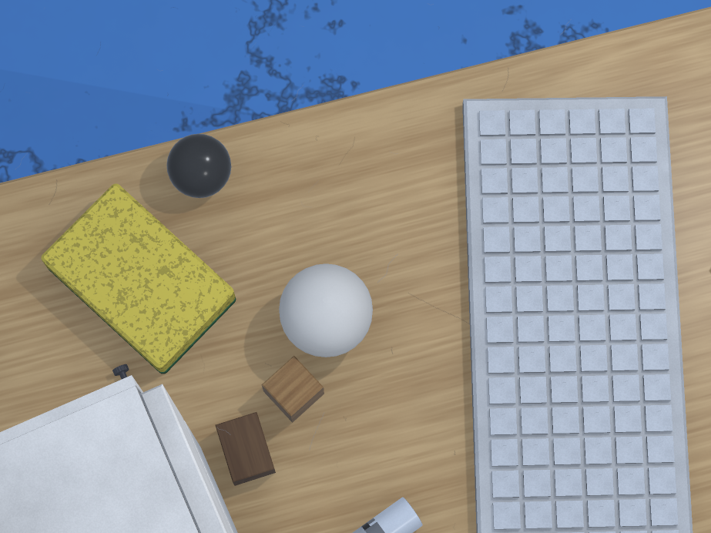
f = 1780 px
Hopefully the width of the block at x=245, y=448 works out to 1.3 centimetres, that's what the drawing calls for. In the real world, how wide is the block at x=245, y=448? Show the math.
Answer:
Distance from the camera ≈ 106.6 cm
Edges: (224, 455), (266, 442)
Span in the image = √((266 - 224)² + (455 - 442)²) = 44 px
Actual span = distance from the camera × span in the image / focal length = 106.6 × 44 / 1780 = 2.6 cm
